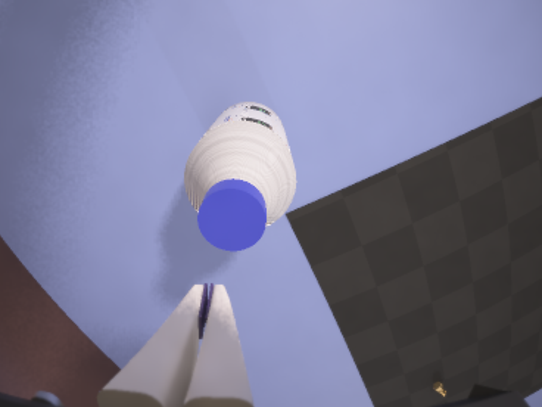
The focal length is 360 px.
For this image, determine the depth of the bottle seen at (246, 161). approximately 17.3 cm
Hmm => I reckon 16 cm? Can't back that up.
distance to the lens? approximately 17.3 cm
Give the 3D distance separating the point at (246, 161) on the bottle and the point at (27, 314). approximately 50.6 cm
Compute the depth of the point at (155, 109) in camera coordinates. approximately 29.8 cm
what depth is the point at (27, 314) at approximately 45.3 cm
